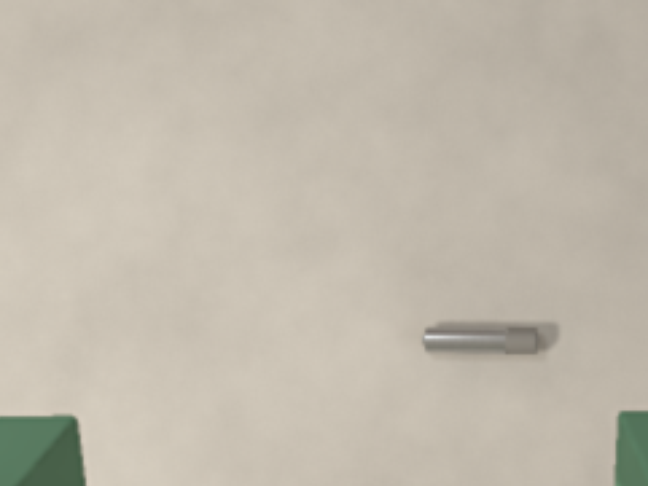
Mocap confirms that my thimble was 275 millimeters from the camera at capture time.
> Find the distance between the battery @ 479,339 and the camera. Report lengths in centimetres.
36.4
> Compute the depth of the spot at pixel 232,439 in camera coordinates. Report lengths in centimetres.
39.5
